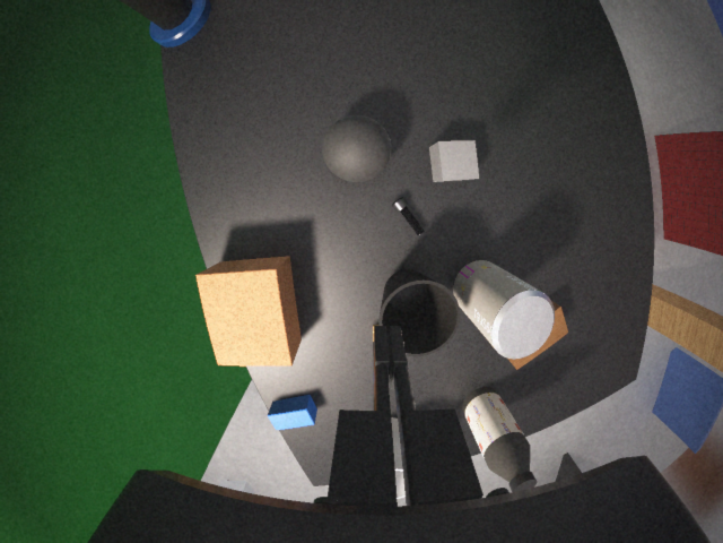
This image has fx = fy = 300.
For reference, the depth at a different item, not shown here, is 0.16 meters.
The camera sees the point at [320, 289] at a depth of 0.34 meters.
